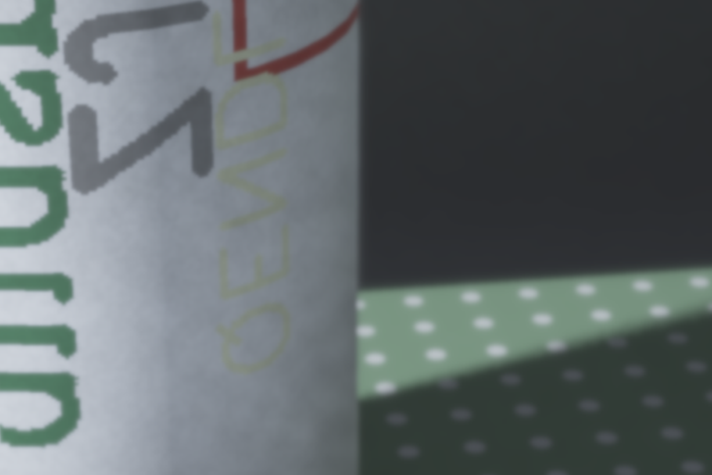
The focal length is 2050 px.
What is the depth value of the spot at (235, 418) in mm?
~213 mm

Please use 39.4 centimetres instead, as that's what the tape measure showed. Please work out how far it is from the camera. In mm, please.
394 mm

